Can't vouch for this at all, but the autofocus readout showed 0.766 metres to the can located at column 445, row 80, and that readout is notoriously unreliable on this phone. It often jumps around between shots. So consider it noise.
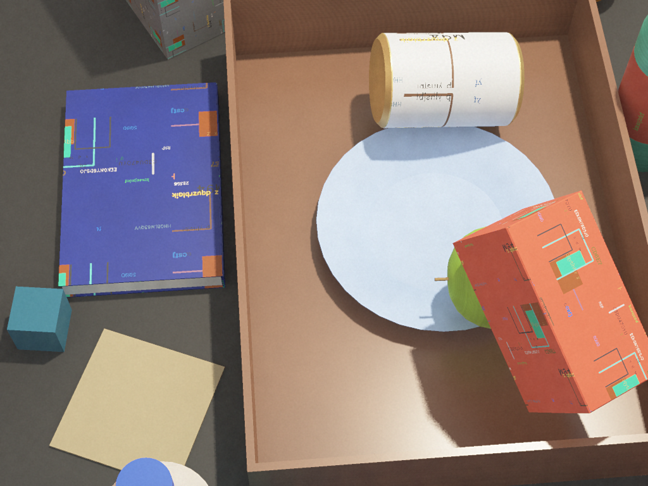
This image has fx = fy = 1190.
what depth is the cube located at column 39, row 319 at 0.866 metres
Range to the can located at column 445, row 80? 0.907 metres
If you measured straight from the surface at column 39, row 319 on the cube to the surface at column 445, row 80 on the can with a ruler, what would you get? 0.353 metres
